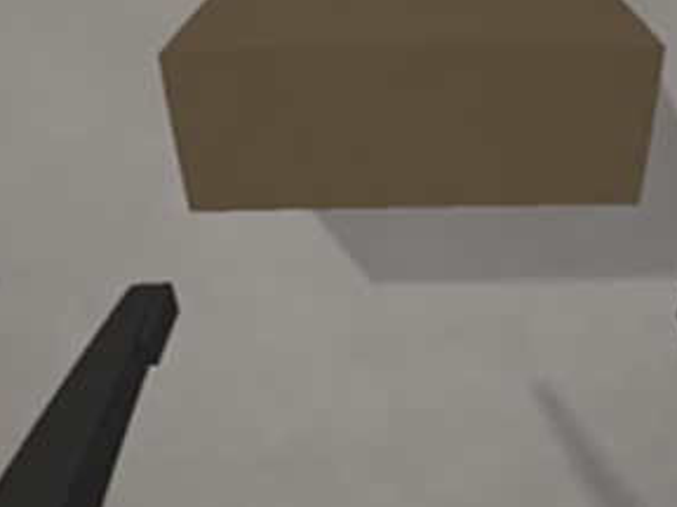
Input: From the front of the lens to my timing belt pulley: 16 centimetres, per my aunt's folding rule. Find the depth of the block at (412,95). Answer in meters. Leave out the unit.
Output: 0.189
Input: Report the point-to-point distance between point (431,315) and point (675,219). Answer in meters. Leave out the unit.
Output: 0.121
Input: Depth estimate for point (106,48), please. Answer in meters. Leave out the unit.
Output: 0.258
